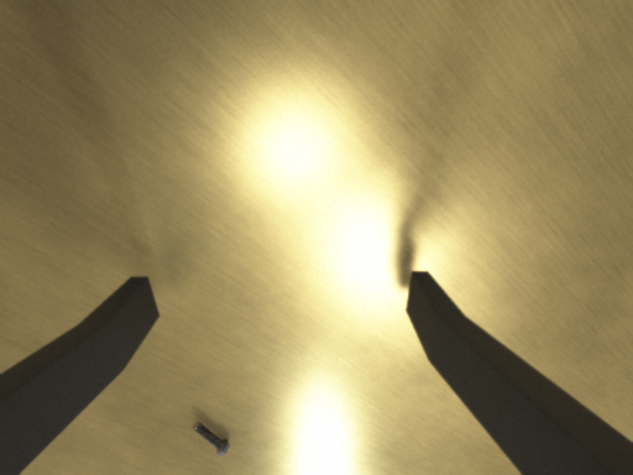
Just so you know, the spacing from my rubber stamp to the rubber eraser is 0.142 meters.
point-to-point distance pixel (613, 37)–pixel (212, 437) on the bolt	0.216 meters
